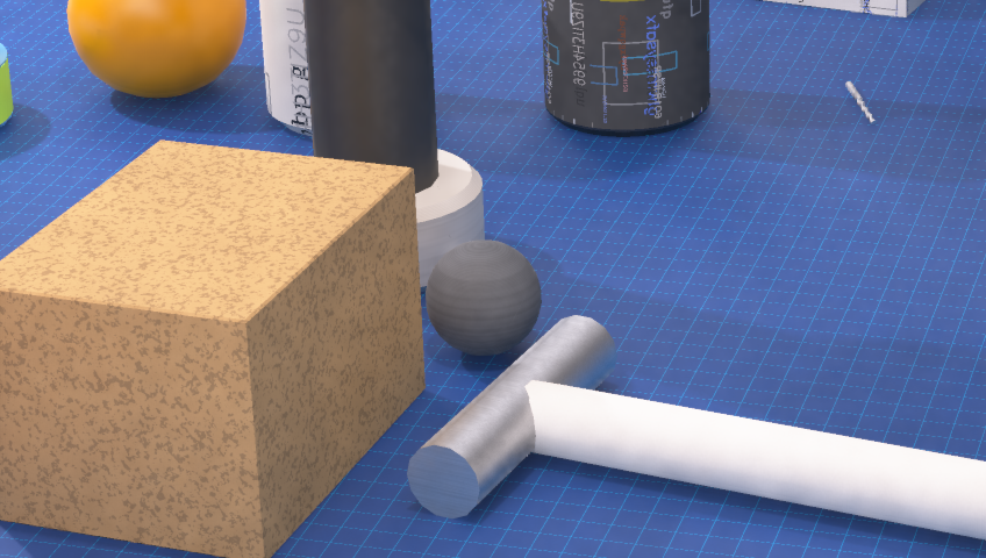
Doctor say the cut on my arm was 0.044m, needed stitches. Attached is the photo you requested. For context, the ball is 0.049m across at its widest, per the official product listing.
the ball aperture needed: 0.049m
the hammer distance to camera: 1.118m
